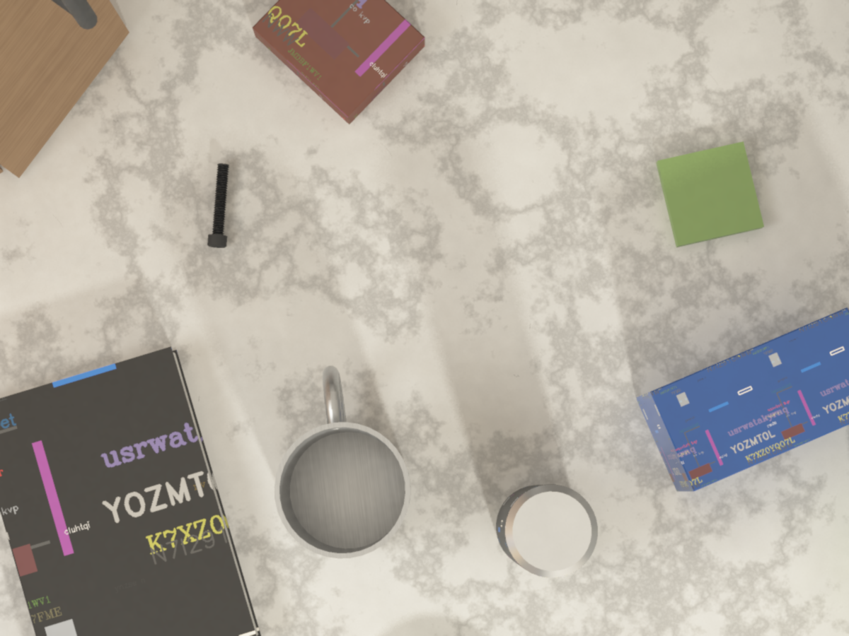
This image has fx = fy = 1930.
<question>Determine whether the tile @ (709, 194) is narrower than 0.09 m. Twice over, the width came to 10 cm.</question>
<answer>no</answer>
